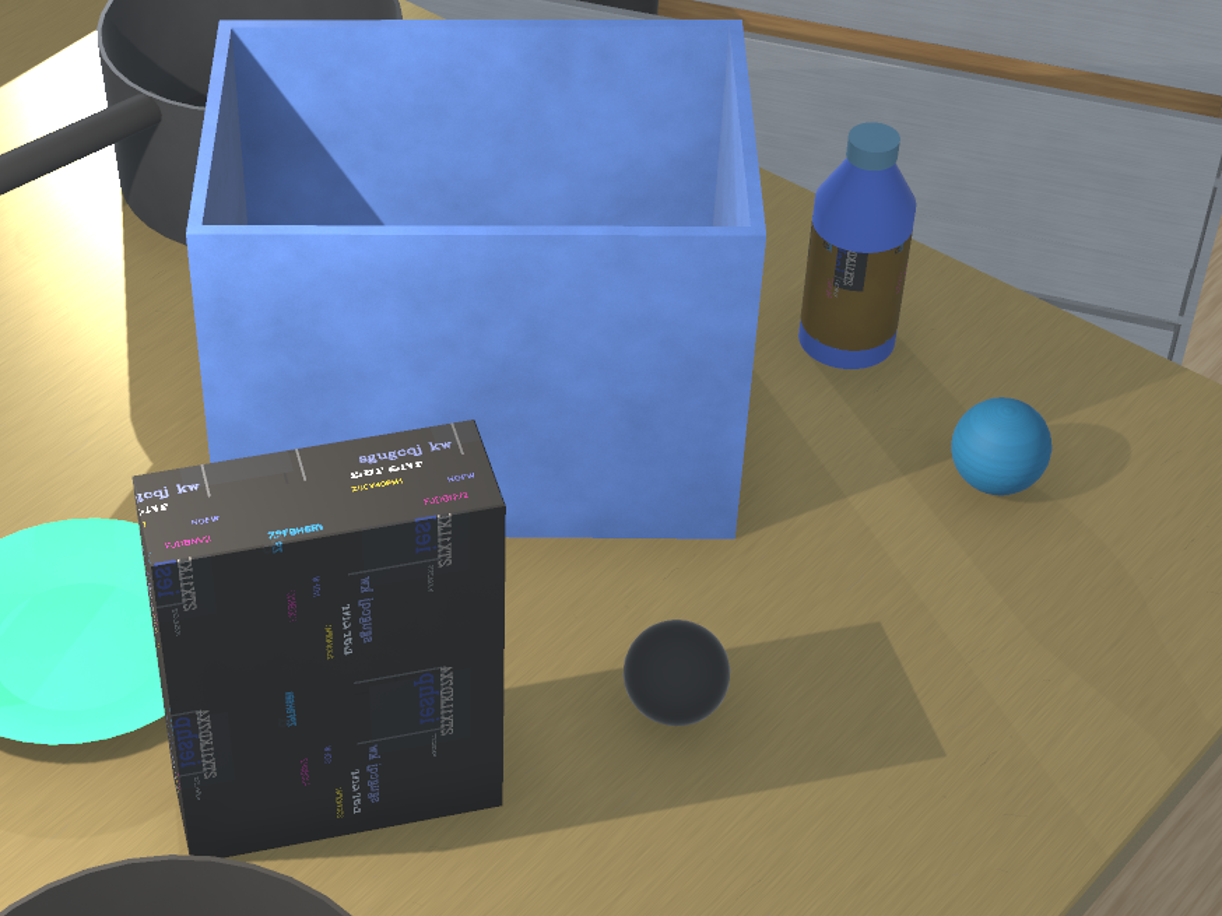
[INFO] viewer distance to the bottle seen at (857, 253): 145.9 centimetres
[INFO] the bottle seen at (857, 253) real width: 5.9 centimetres
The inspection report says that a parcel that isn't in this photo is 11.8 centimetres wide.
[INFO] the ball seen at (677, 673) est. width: 5.5 centimetres
